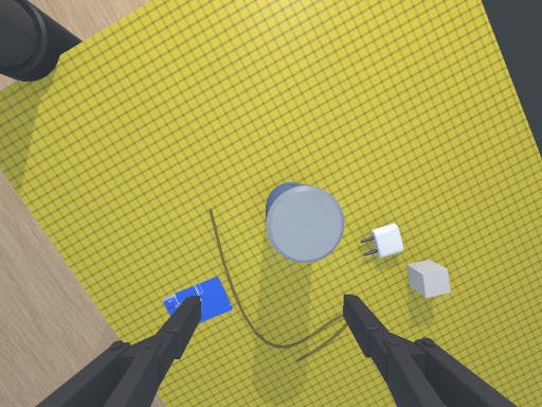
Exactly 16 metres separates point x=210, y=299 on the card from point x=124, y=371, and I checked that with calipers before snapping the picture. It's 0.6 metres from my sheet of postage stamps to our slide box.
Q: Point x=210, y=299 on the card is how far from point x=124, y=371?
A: 16 metres can't be right. It looks like about 0.232 metres.
